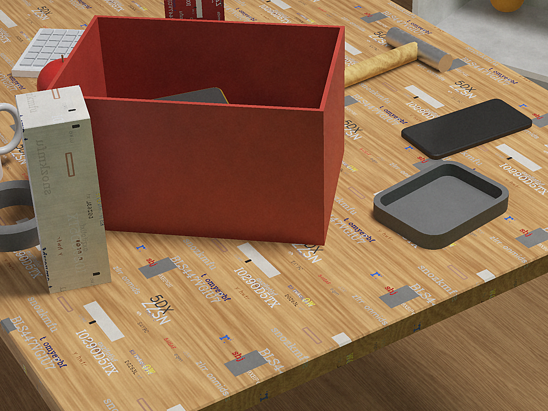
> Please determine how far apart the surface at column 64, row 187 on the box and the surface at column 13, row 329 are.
It comes to 0.5 feet.
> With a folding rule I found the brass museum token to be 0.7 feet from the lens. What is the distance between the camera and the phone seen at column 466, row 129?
5 feet or so.
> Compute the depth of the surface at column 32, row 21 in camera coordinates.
6 feet.
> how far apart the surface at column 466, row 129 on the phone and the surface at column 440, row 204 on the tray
Estimated: 0.5 feet.
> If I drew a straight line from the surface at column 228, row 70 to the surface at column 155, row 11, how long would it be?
Roughly 1.4 feet in a straight line.
